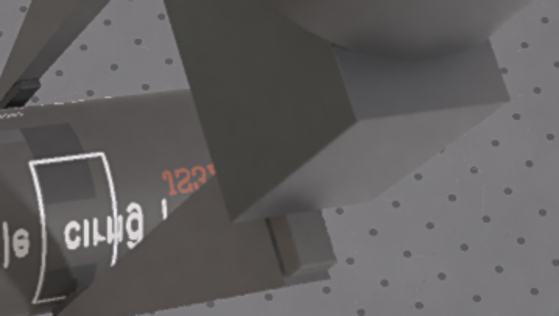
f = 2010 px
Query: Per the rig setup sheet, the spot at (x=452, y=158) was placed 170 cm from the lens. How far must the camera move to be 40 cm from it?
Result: It works out to 130 cm.
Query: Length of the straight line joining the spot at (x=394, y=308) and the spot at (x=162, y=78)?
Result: Straight line: 28.9 cm.
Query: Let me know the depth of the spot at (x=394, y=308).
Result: That's 162.2 cm.
